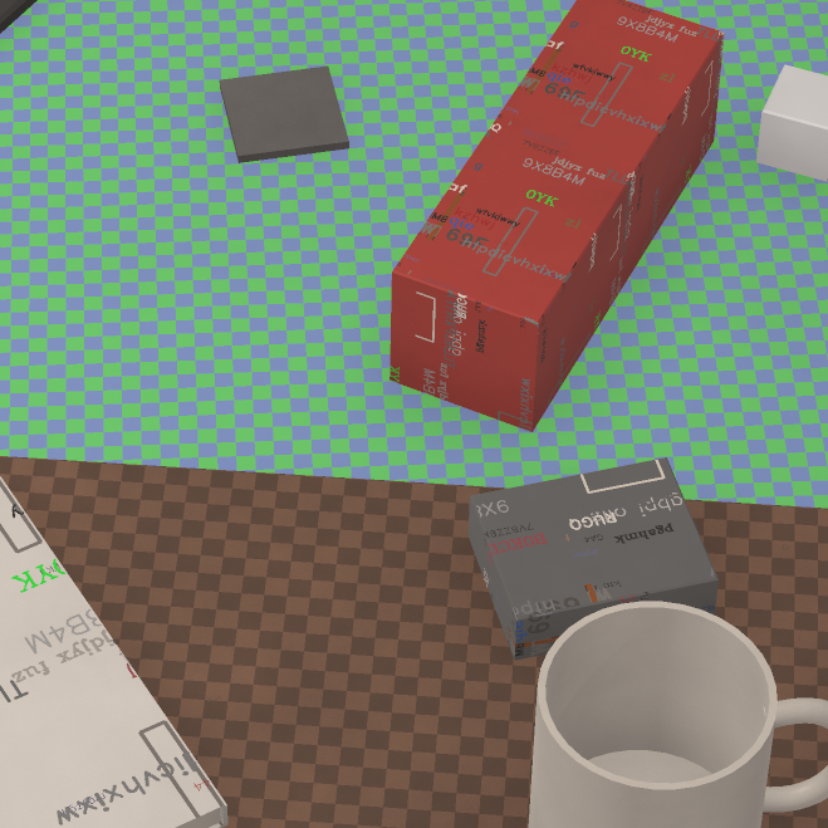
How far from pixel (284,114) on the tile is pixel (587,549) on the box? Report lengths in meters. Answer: Estimated: 0.31 meters.
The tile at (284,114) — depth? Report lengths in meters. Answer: Depth: 1.89 meters.
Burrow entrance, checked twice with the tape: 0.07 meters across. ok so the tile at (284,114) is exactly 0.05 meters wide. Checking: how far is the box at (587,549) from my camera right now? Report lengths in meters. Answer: Depth: 1.64 meters.
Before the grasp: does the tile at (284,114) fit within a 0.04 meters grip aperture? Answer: Nope
